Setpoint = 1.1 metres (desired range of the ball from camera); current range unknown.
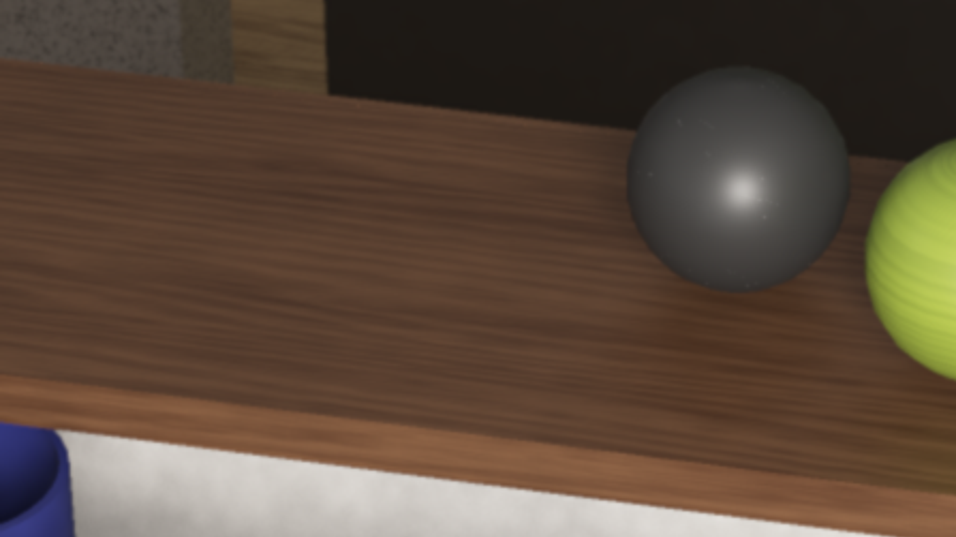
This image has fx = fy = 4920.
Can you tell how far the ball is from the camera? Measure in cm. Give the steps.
Actual span ≈ 6.6 cm
Opposite edges: (659, 259), (818, 100)
Span in pixels = √((818 - 659)² + (259 - 100)²) = 225 px
Depth = focal length · actual span / span in pixels = 4920 · 6.6 / 225 = 144.3 cm
